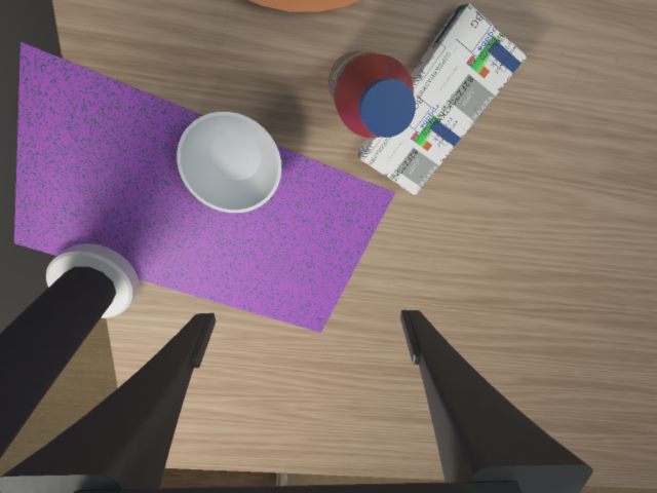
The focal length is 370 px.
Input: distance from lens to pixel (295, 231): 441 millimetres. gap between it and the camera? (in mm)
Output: 441 millimetres
